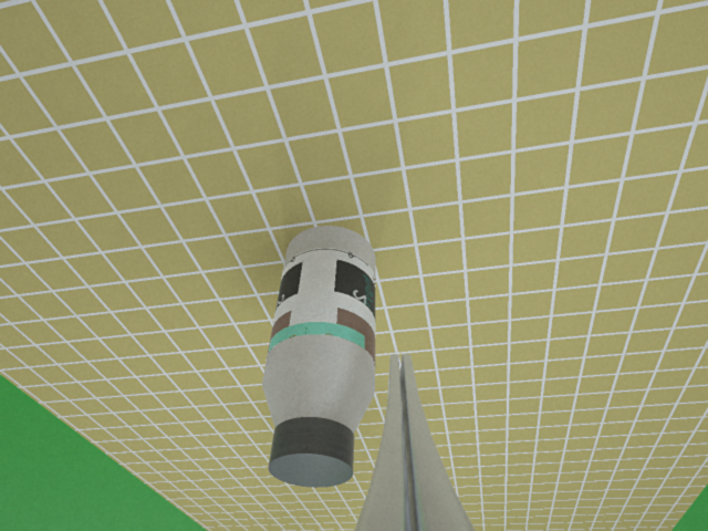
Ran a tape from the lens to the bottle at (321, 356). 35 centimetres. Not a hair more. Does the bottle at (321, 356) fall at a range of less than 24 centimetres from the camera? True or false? false
